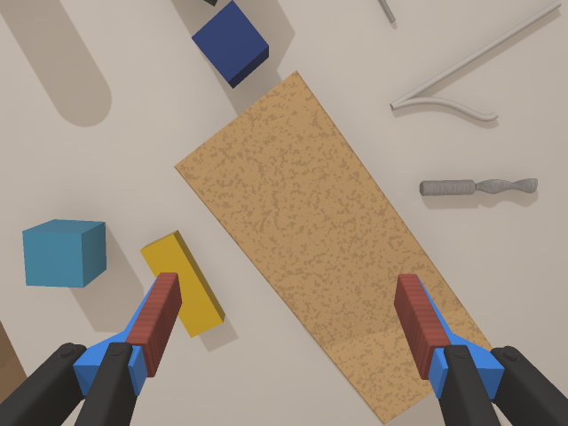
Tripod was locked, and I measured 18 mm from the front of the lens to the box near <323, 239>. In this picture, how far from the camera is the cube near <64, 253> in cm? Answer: about 23 centimetres
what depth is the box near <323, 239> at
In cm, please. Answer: 18 mm can't be right. It looks like about 17.9 centimetres.
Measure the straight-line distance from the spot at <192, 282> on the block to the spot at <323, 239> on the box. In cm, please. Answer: about 11.8 centimetres
